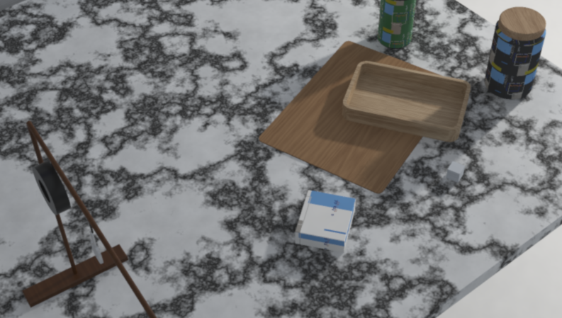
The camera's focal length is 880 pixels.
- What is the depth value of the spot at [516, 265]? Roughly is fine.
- The depth is 226 cm.
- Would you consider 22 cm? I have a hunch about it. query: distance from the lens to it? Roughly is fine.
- 226 cm, roughly.
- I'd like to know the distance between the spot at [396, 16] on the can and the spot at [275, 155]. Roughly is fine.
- Straight line: 37 cm.
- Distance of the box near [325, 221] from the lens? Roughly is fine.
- 138 cm.
